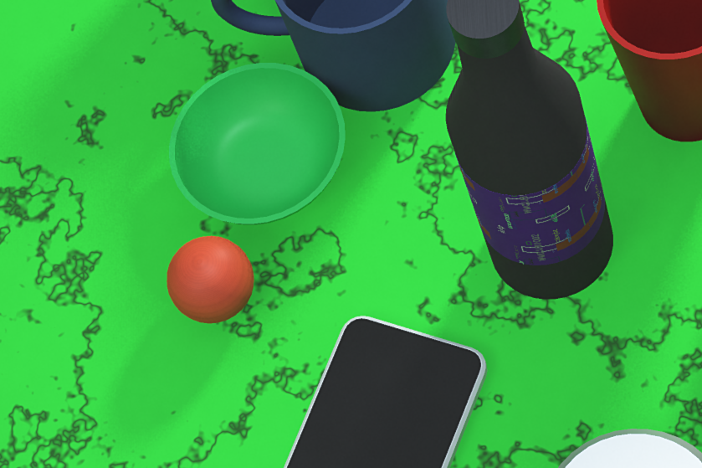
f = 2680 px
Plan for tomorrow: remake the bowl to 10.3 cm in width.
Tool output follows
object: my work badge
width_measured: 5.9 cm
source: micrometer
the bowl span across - 8.9 cm
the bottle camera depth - 115.6 cm
